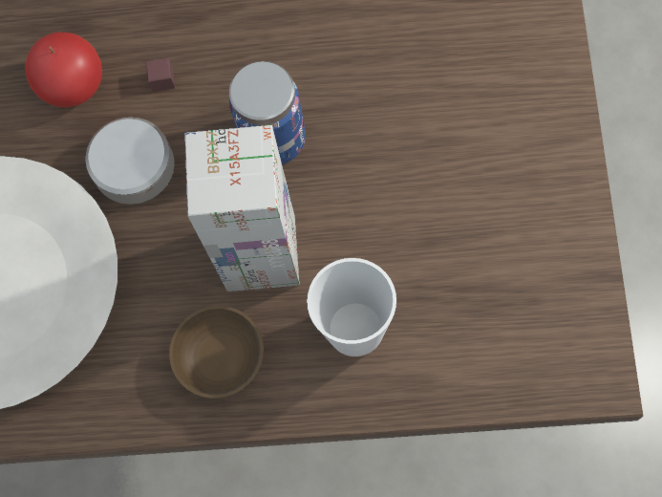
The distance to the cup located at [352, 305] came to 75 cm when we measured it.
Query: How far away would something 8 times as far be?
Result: 600 cm.
